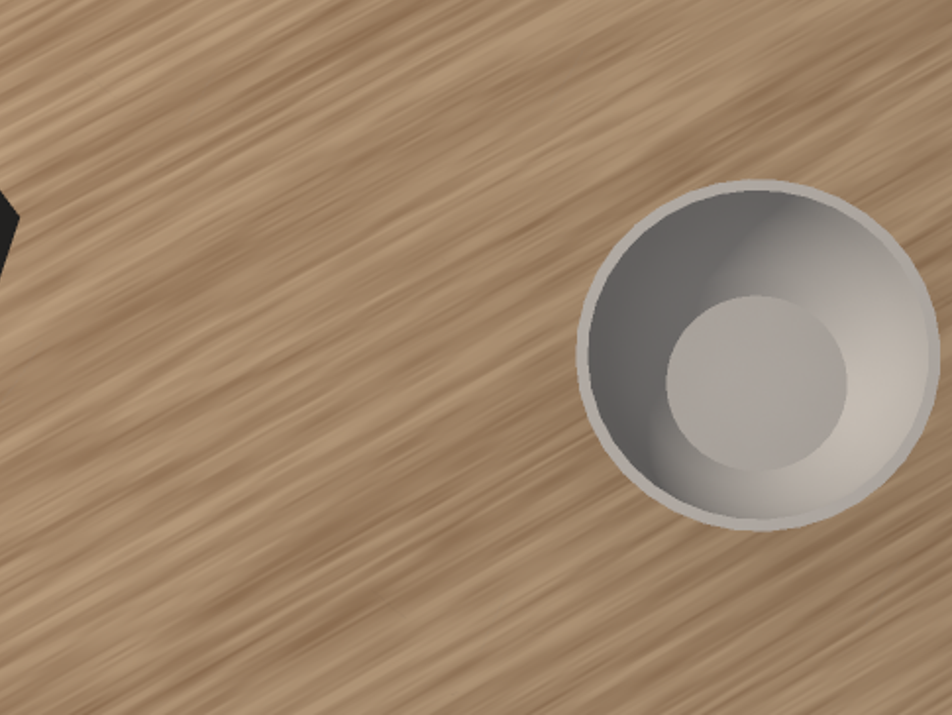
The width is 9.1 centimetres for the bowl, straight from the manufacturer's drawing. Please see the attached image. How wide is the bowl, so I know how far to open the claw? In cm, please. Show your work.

Actual size = 9.1 cm, as given
No estimate is needed, so the answer is 9.1 cm.
